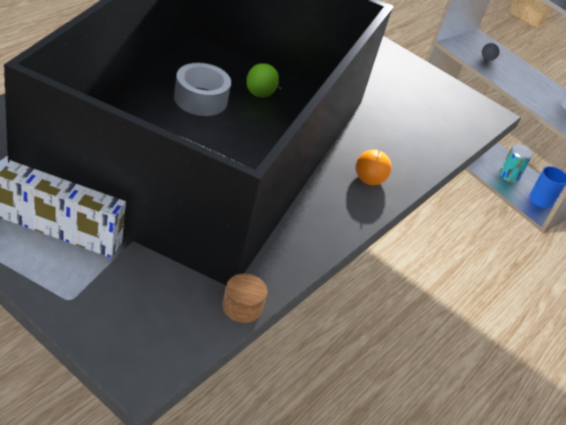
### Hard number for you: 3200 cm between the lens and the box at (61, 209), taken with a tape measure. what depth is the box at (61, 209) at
About 113.9 cm, going by the photo. Is 3200 cm a typo?

